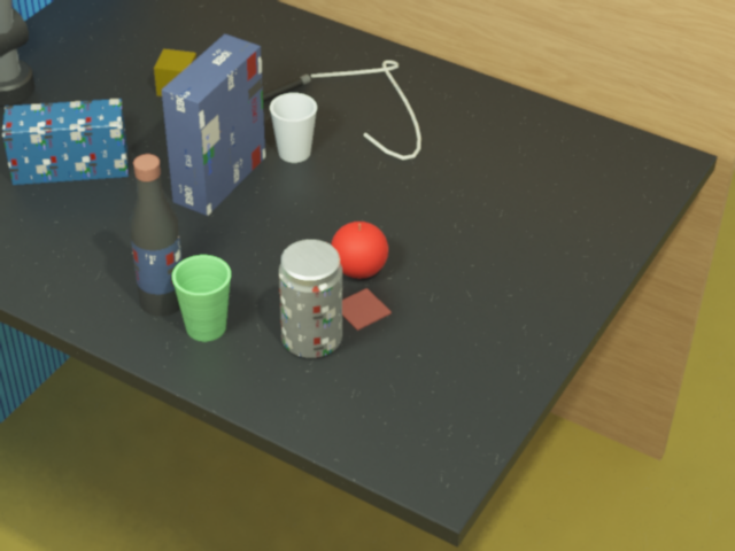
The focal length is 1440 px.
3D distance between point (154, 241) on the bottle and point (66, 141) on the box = 0.32 m
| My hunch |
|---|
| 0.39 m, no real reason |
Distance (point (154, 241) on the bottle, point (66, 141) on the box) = 0.32 m
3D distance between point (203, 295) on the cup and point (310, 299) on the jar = 0.13 m
